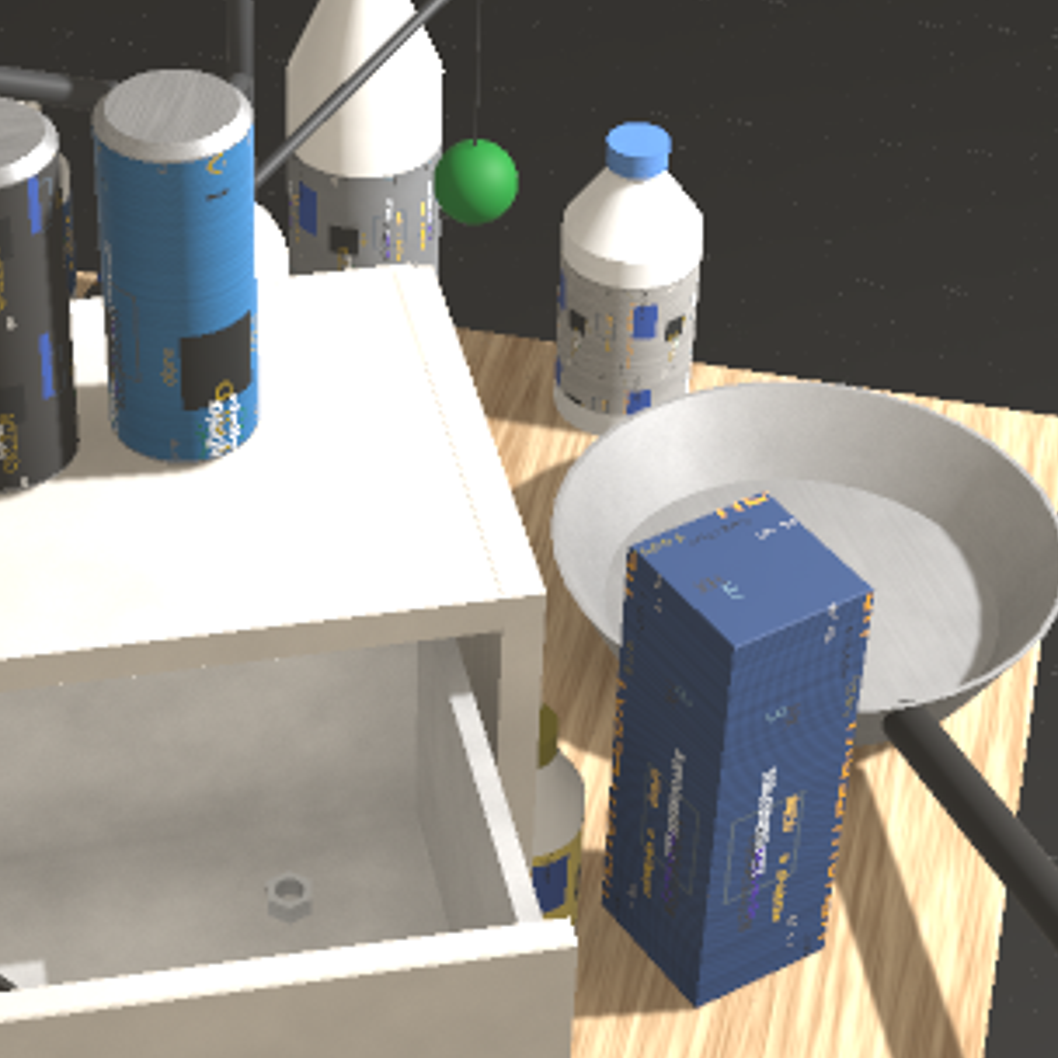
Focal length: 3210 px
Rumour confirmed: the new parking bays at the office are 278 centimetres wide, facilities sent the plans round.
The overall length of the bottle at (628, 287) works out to 15 centimetres.
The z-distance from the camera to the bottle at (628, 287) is 157 centimetres.
